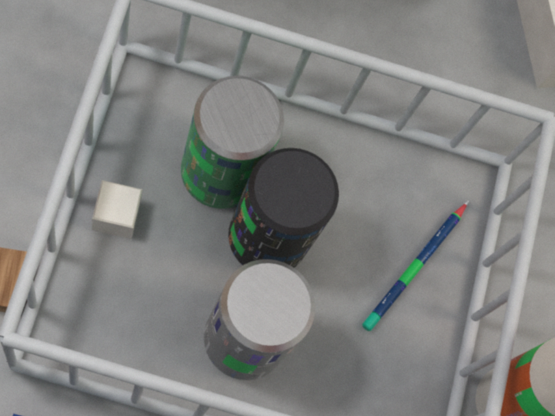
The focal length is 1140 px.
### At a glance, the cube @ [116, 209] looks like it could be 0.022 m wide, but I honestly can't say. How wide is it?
around 0.032 m

